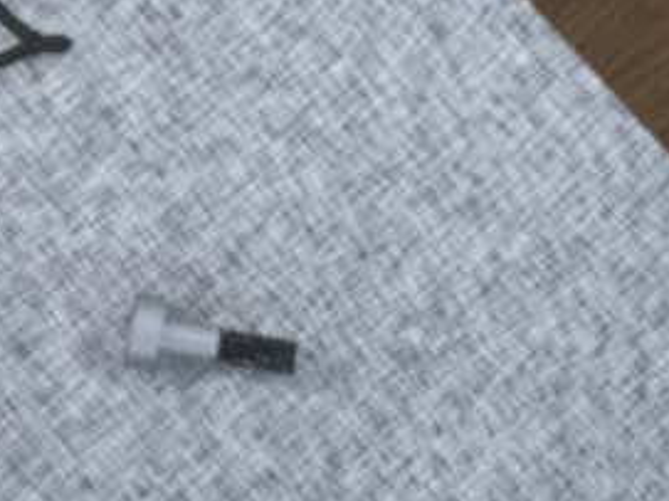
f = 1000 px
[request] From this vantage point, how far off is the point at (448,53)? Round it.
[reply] That's 44 cm.
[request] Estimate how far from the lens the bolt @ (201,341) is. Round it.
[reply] Around 40 cm.
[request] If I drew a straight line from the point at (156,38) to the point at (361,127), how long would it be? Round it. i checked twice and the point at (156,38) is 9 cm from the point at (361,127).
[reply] It comes to 9 cm.
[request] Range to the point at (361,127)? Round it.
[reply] Depth: 40 cm.
